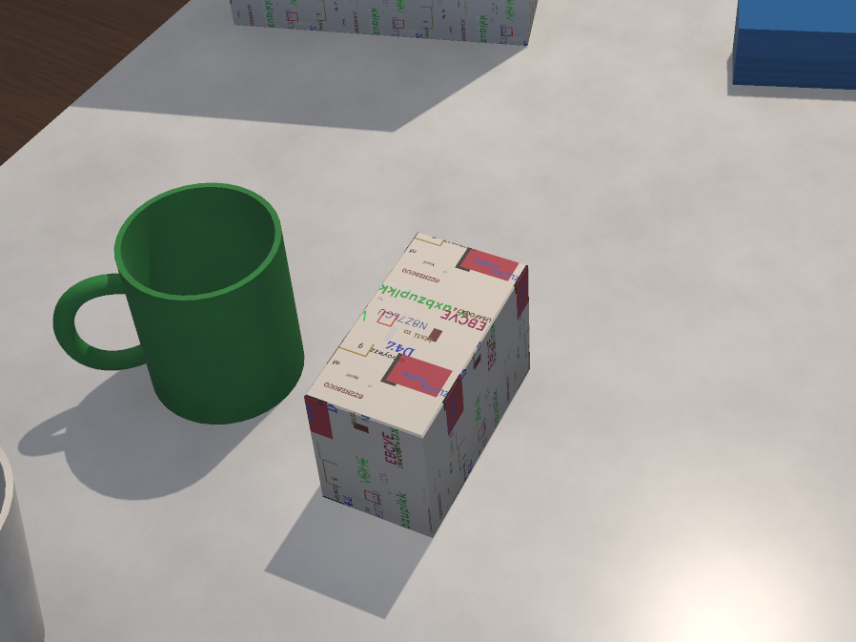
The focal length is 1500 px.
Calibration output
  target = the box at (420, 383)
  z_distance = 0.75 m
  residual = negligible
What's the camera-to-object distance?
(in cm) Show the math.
Depth = 75.0 cm (given)
So the depth is 75.0 cm.
